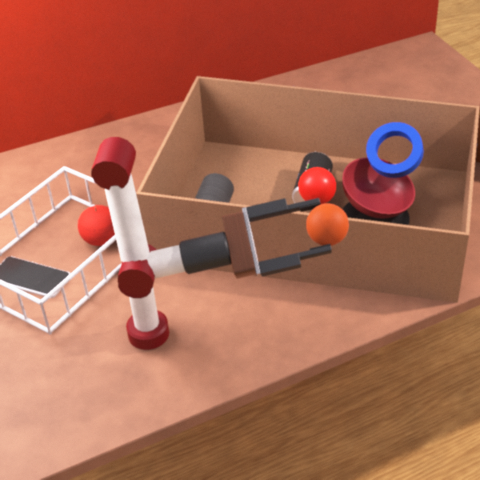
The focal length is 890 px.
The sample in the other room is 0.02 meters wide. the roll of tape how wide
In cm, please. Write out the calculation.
Distance: about 180.4 cm
Edges: (366, 150), (422, 150)
Apparent size = 422 - 366 = 56 px
Actual size = distance * apparent size / focal length = 180.4 * 56 / 890 = 11.4 cm
